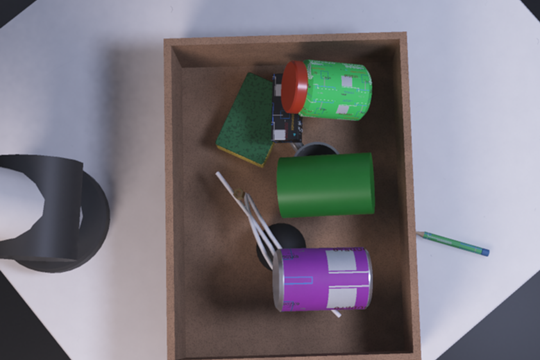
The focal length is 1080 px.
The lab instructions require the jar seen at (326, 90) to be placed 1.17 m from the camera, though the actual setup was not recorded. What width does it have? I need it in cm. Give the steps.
Distance from the camera ≈ 129.7 cm
Endpoints: (324, 117), (328, 61)
Apparent size = √((328 - 324)² + (117 - 61)²) = 56 px
Real size = distance from the camera × apparent size / focal length = 129.7 × 56 / 1080 = 6.7 cm
